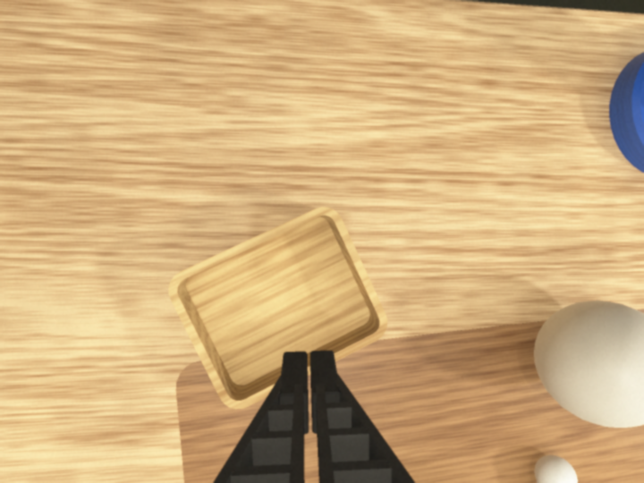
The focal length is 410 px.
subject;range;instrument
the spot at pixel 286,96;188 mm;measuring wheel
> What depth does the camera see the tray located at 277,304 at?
187 mm
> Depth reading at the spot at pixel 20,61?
173 mm
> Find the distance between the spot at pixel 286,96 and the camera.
188 mm
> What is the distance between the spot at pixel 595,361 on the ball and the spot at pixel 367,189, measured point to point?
117 mm
